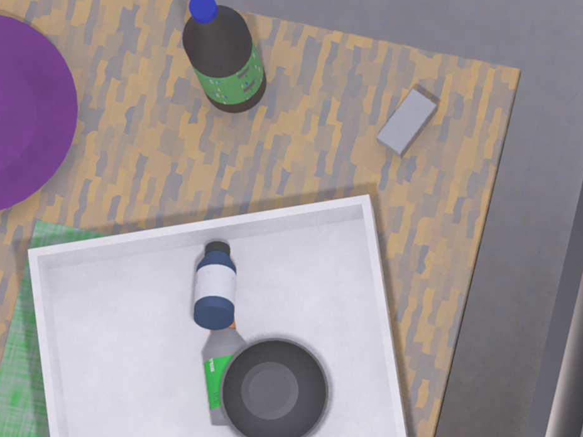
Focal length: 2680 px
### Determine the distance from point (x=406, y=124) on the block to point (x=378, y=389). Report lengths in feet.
1

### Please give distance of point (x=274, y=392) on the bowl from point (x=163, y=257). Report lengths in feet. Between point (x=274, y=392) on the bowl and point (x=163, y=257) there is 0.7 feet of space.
0.7

